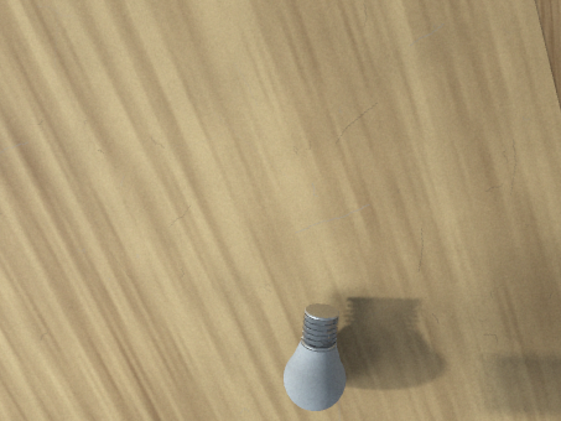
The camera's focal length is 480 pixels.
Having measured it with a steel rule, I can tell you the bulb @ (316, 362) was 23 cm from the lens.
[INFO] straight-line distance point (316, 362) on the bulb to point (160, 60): 16 cm
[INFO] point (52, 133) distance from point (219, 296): 12 cm
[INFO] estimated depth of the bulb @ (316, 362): 23 cm
